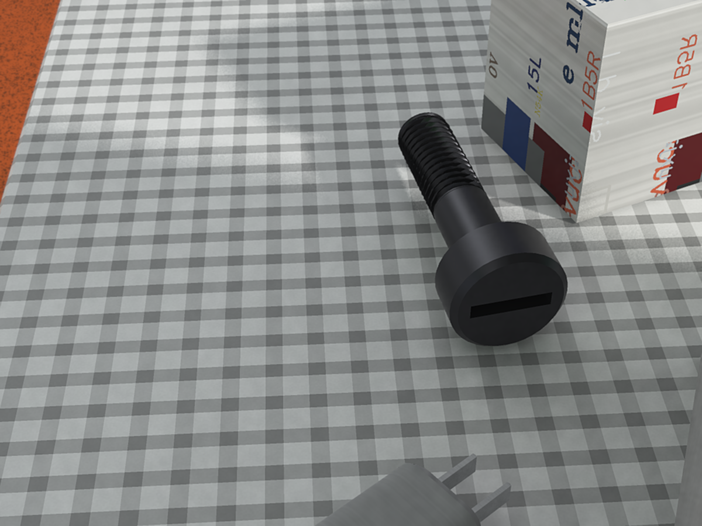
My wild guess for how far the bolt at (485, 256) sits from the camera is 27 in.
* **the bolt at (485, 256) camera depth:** 13 in
